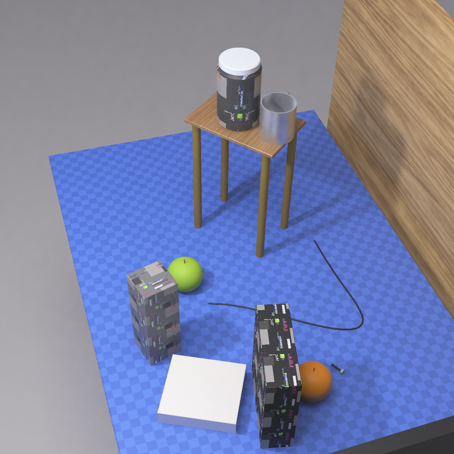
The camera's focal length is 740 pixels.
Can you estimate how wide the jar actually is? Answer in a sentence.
My estimate is 0.09 m.
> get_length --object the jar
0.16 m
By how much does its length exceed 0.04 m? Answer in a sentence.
Going by the figure you gave, it's 0.12 m.
